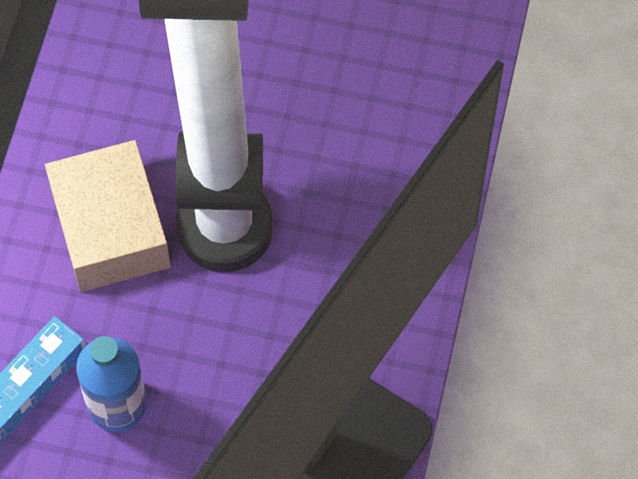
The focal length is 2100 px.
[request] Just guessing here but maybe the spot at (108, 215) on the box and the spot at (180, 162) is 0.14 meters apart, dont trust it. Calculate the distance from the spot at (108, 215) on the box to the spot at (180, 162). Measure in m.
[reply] Roughly 0.16 meters
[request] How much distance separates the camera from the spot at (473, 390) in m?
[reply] Roughly 3.31 meters
